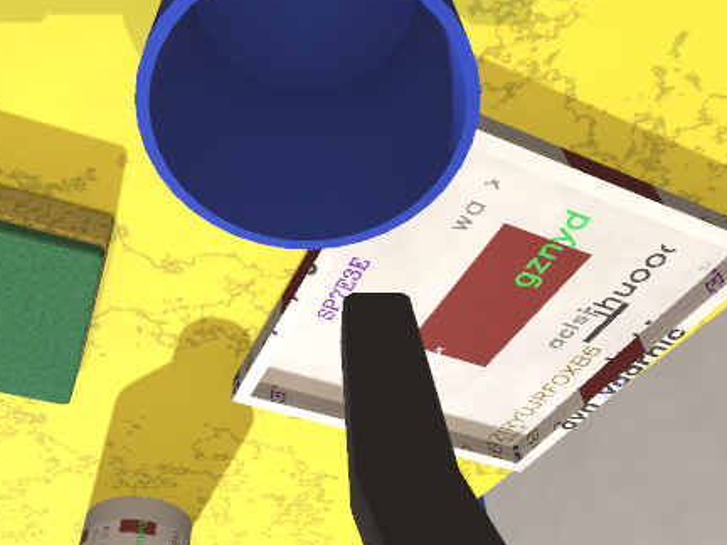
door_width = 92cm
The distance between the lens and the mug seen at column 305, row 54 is 22.7cm.
